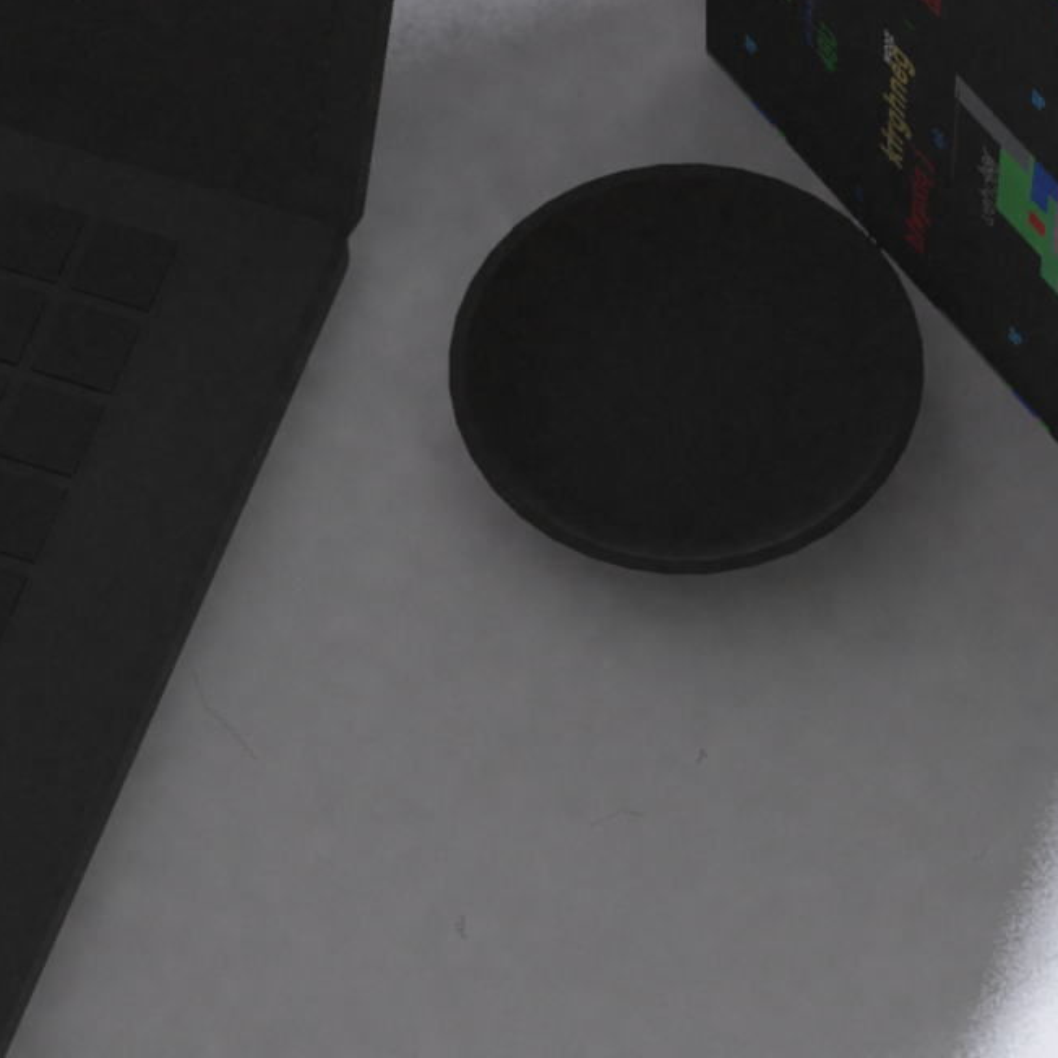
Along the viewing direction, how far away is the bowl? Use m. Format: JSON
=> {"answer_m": 1.092}
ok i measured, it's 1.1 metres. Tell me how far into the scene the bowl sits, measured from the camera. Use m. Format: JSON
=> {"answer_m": 1.1}
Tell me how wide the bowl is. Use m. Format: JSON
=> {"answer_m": 0.089}
